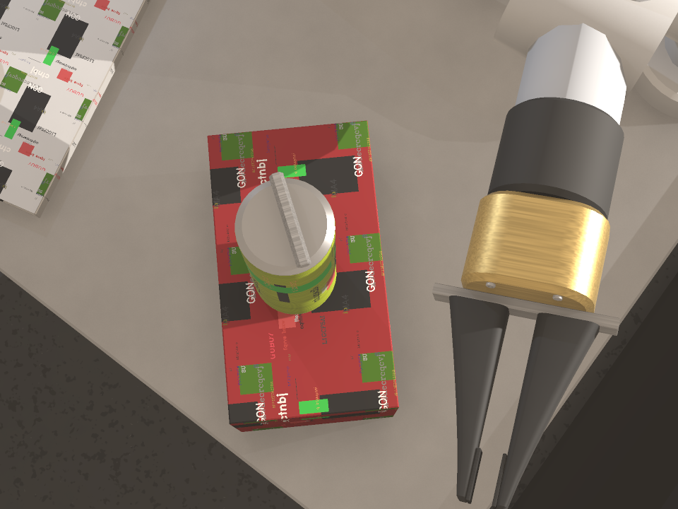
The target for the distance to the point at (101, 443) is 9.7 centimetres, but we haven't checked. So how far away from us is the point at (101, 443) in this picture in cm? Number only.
152
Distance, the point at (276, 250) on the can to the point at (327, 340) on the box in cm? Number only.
13.9
